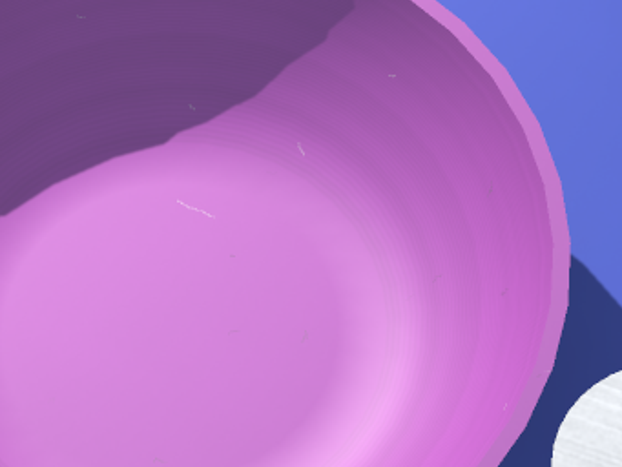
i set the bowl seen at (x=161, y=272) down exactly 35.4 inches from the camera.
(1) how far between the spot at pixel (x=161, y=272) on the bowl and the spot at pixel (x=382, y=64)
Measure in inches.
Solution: 2.1
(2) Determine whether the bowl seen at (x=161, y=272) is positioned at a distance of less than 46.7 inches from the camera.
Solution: yes
